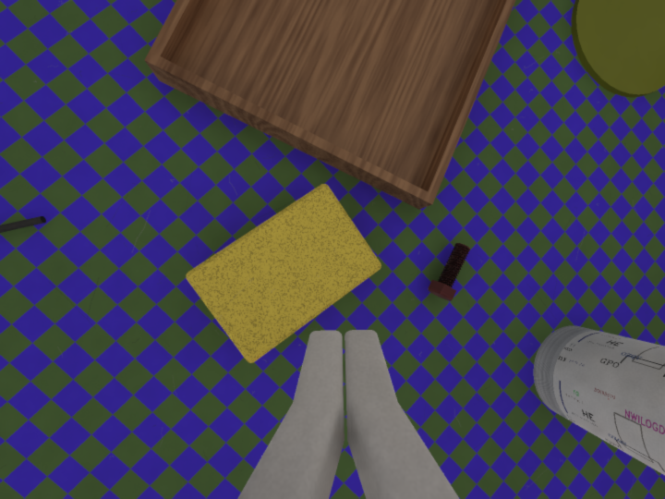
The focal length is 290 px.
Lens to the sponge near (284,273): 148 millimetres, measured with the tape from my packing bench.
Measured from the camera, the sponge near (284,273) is 148 millimetres away.
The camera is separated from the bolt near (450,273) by 181 millimetres.
